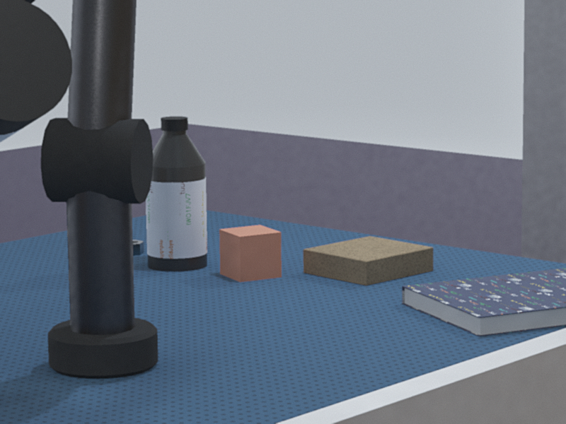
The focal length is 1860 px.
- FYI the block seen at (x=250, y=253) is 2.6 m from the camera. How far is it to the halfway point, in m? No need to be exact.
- 1.3 m
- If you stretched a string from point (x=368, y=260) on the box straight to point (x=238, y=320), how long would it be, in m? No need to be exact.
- 0.3 m
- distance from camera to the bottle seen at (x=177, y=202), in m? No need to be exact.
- 2.7 m
